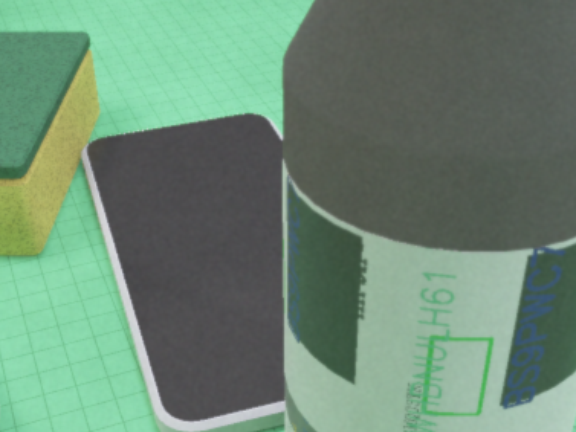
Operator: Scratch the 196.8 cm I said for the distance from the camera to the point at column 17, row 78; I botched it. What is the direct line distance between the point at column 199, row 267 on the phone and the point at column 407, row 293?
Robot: 14.6 cm or so.
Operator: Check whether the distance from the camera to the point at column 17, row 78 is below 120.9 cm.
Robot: yes
